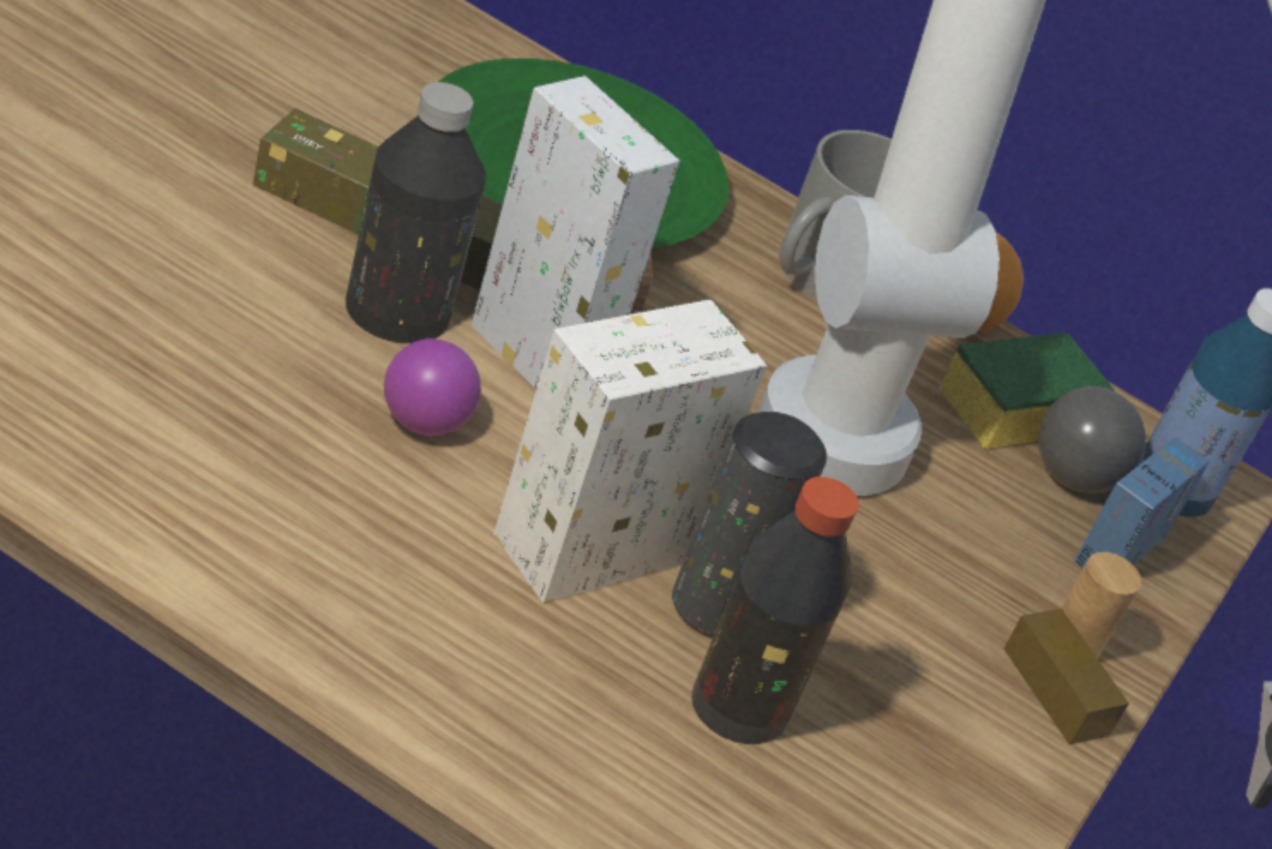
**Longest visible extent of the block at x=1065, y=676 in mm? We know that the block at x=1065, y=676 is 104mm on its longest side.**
104mm

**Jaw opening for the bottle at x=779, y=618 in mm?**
approx. 68mm

